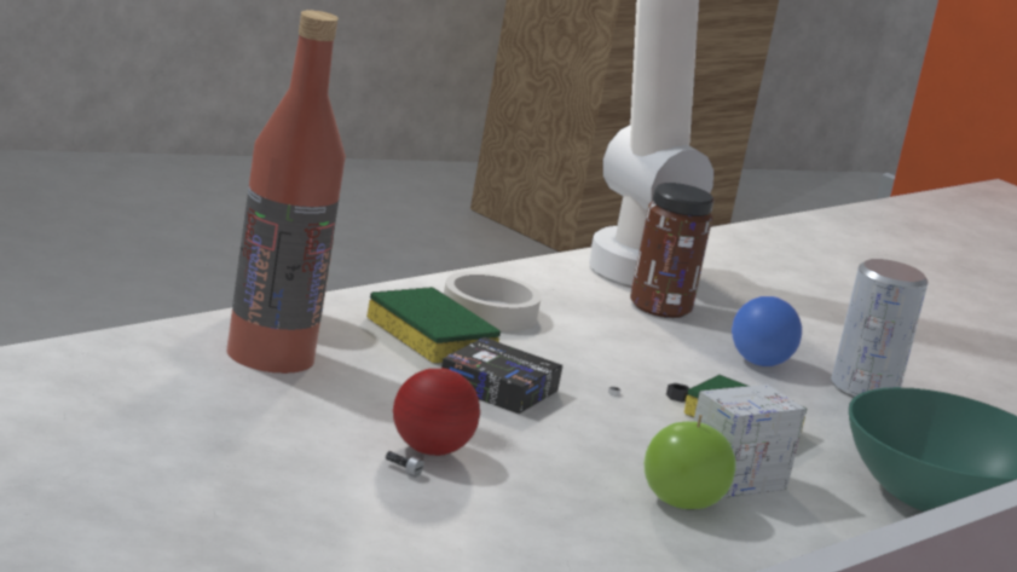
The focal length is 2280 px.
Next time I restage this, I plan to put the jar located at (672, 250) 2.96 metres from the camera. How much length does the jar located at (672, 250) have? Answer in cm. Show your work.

Distance ~ 222.1 cm
Edge pixels: (658, 316), (686, 185)
Apparent size = sqrt((686 - 658)**2 + (316 - 185)**2) = 134 px
Physical size = distance * apparent size / focal length = 222.1 * 134 / 2280 = 13.1 cm
